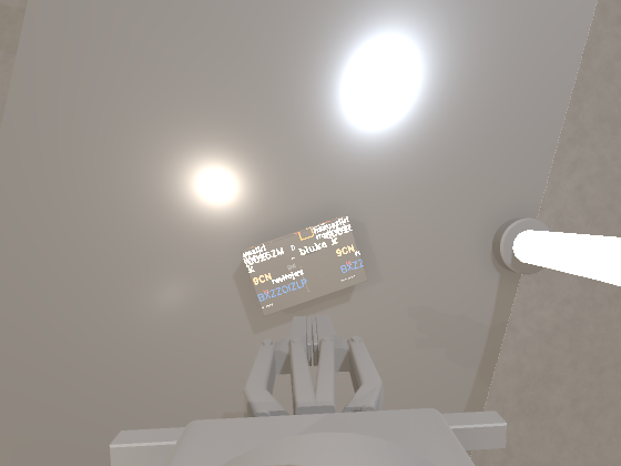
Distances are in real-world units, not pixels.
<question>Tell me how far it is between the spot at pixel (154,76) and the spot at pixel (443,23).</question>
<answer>0.456 metres</answer>
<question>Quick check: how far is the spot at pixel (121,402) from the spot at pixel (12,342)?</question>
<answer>0.19 metres</answer>
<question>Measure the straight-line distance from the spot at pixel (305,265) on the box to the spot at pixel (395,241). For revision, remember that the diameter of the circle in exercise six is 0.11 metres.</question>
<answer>0.157 metres</answer>
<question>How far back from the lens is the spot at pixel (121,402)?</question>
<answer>0.421 metres</answer>
